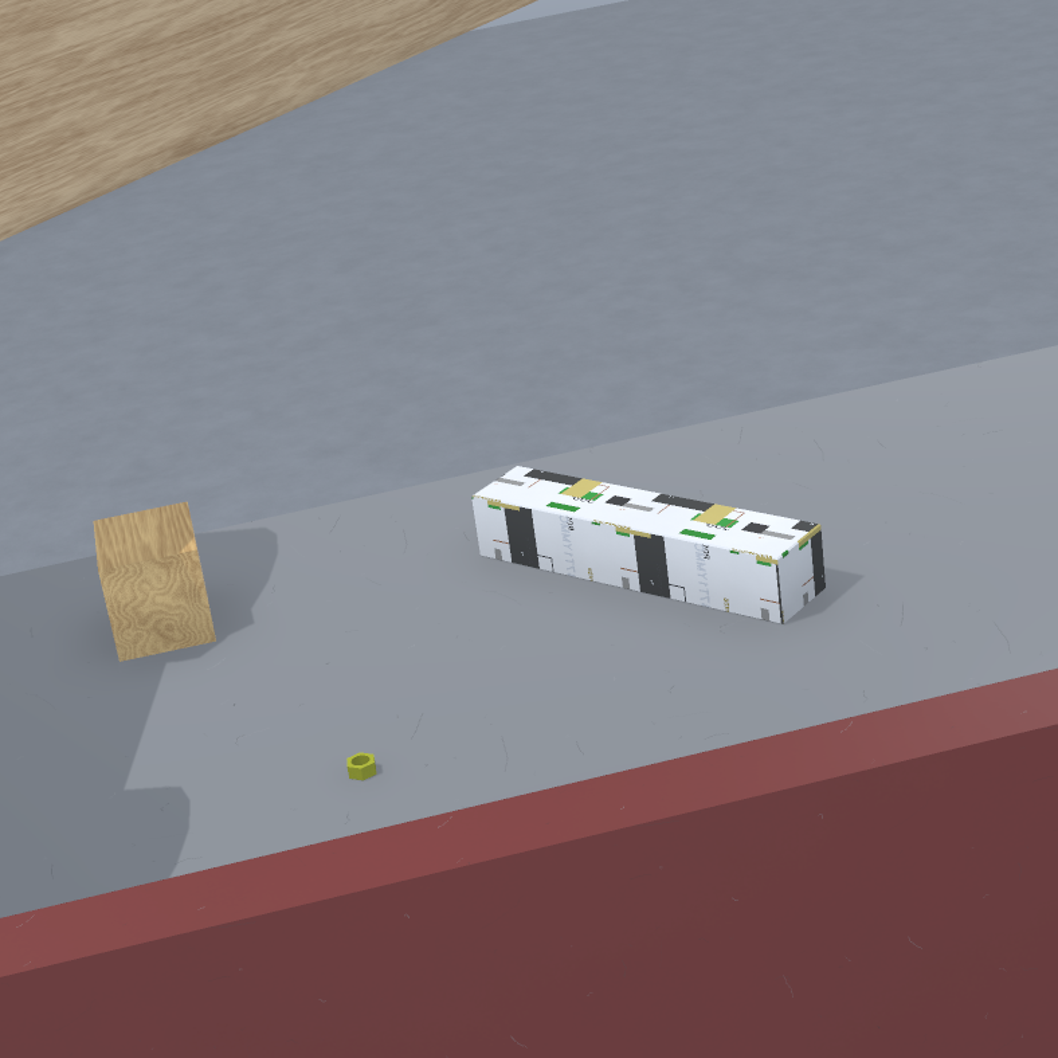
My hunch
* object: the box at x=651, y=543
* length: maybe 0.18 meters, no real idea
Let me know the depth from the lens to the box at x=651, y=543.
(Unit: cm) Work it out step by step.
Real span ≈ 19.8 cm
Edges: (474, 511), (825, 578)
Span in pixels = √((825 − 474)² + (578 − 511)²) = 357 px
Focal length ≈ 2230 px
Distance from the camera = focal length × real span / span in pixels = 2230 × 19.8 / 357 = 123.7 cm
